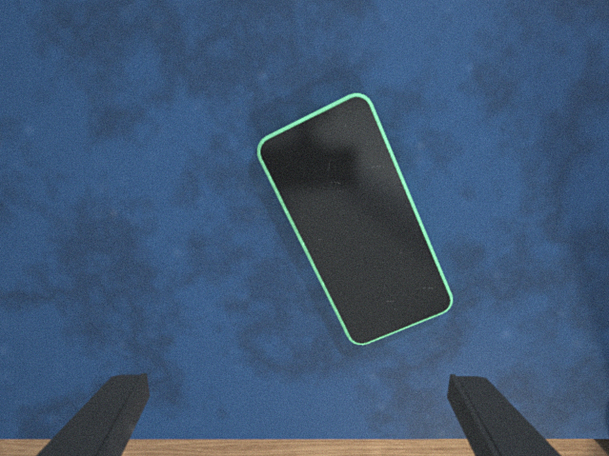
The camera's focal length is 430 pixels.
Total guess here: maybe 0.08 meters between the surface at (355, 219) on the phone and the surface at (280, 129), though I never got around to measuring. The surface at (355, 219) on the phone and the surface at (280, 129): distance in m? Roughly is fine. 0.07
